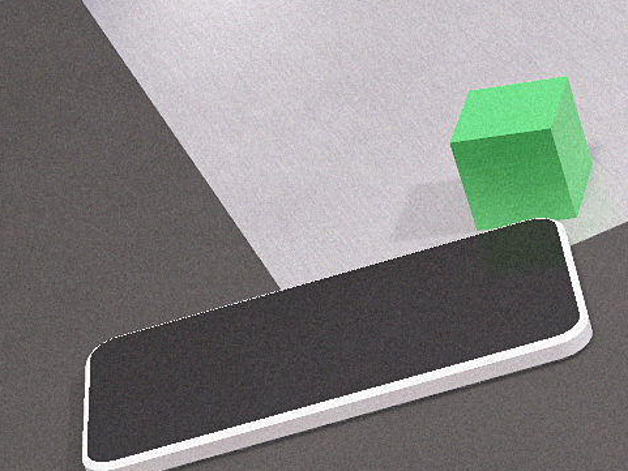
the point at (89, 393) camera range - 35.5 in
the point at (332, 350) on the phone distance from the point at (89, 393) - 3.1 in
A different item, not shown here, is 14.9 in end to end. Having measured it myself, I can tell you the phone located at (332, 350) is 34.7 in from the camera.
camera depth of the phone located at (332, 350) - 34.7 in
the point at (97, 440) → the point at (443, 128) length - 7.6 in
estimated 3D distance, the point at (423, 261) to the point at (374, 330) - 1.5 in
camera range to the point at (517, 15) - 41.8 in
